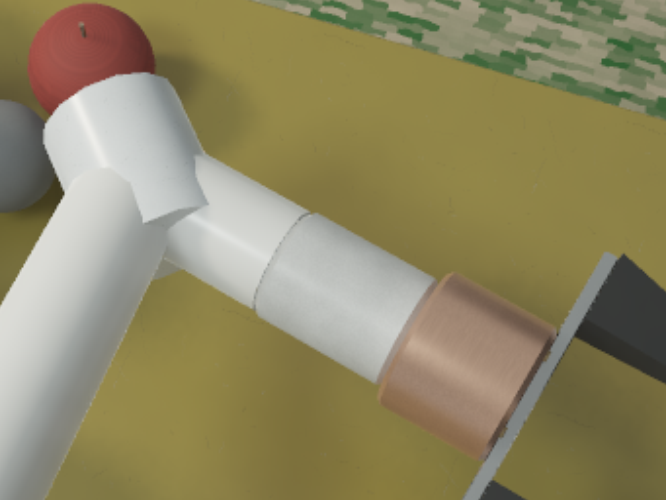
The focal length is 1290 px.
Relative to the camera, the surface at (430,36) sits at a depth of 173.6 cm.
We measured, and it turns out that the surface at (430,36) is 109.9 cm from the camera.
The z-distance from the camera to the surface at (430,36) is 109.9 cm.
